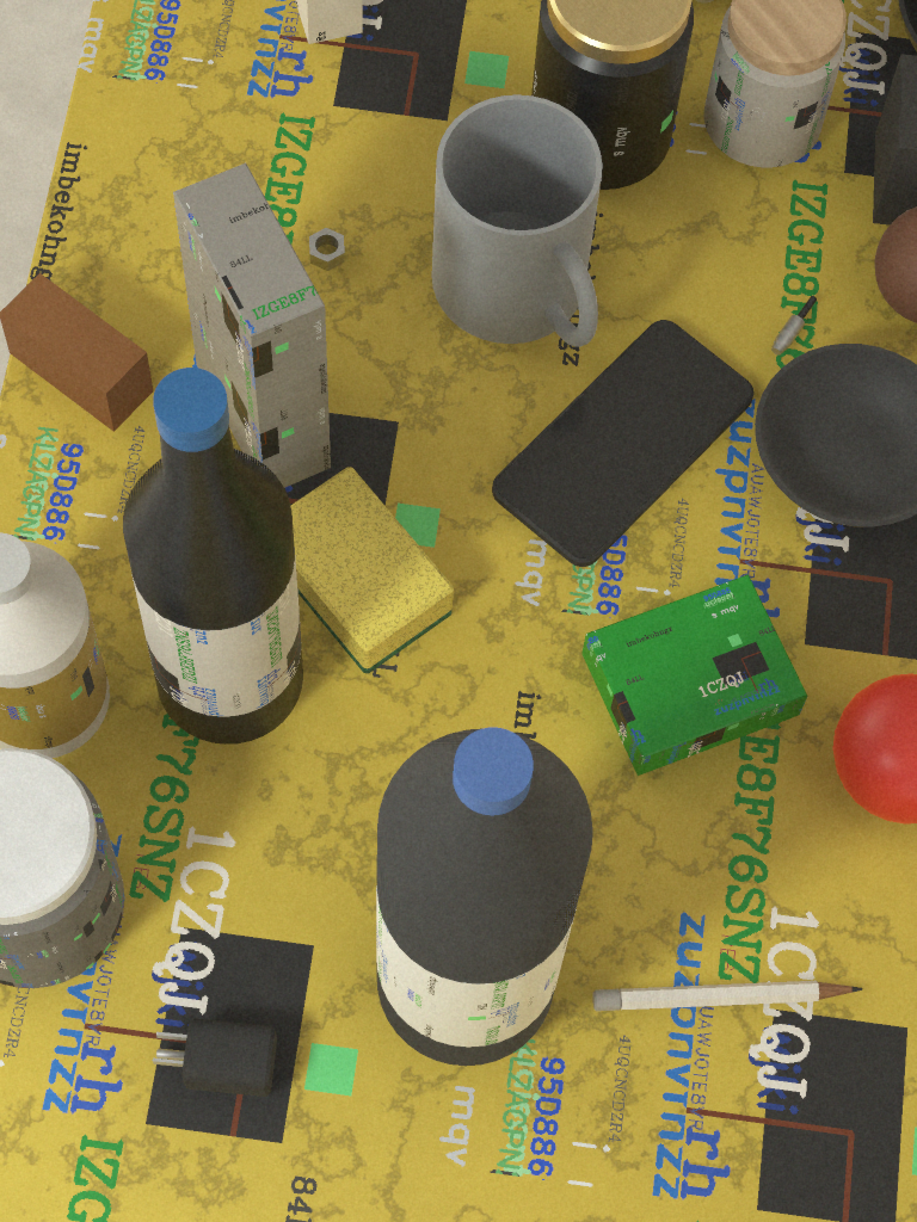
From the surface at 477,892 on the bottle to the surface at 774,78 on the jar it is 561 mm.
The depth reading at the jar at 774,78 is 1335 mm.
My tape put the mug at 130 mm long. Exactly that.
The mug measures 79 mm across.
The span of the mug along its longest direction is 130 mm.
